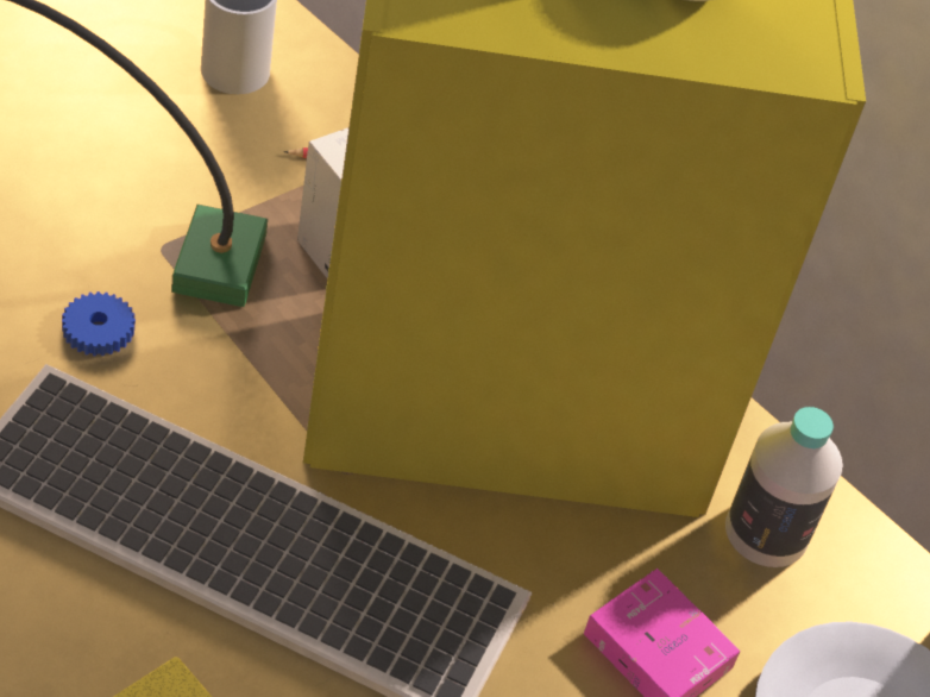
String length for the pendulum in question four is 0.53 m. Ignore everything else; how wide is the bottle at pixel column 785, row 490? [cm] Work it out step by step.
Distance: about 155.3 cm
Edge pixels: (746, 467), (827, 504)
Size in pixels = sqrt((827 - 746)^2 + (504 - 467)^2) = 89 px
Focal length: about 2010 px
Real size = distance * size in pixels / focal length = 155.3 * 89 / 2010 = 6.9 cm
